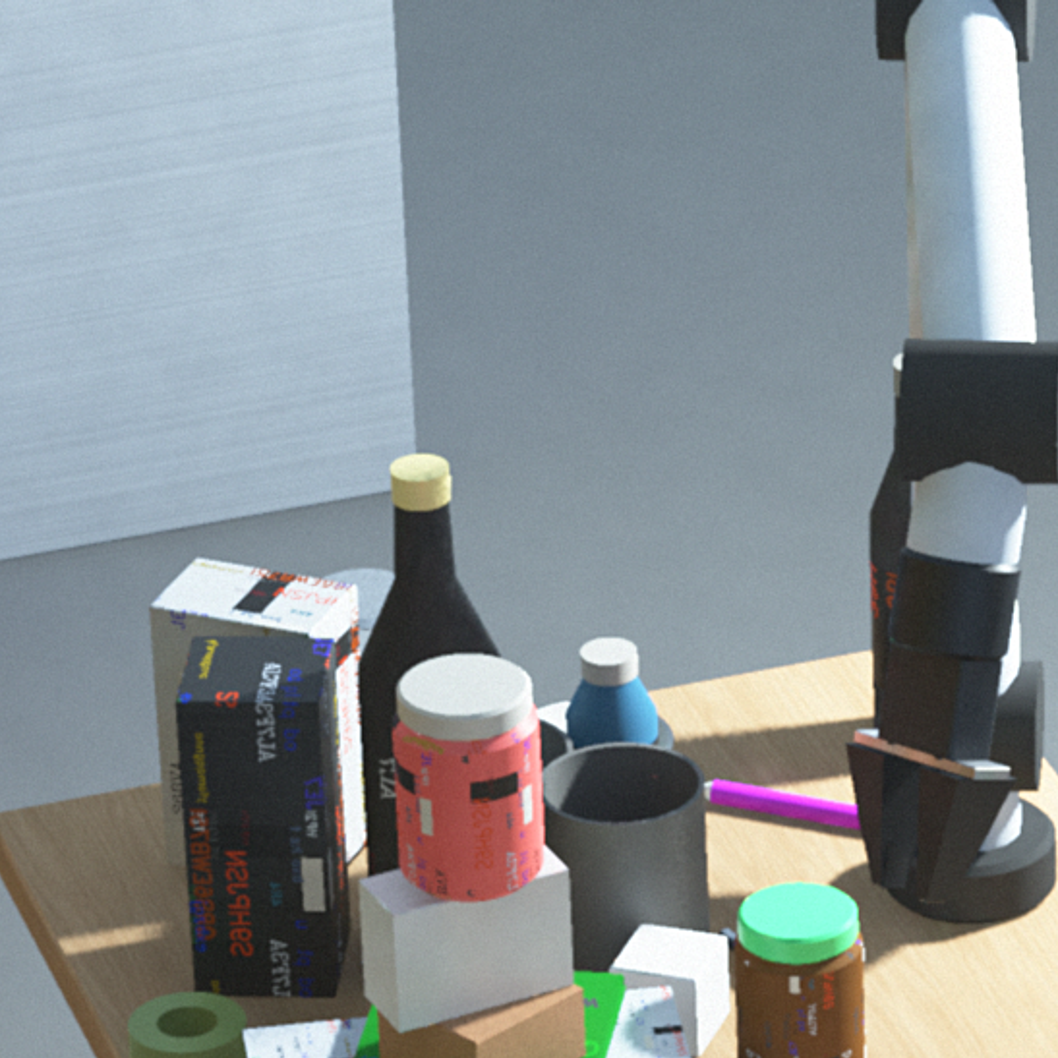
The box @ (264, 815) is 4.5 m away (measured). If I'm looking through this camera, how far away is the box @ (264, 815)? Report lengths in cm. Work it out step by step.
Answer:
Depth = 450.0 cm (as stated)
There's nothing to calculate: the depth is 450.0 cm.
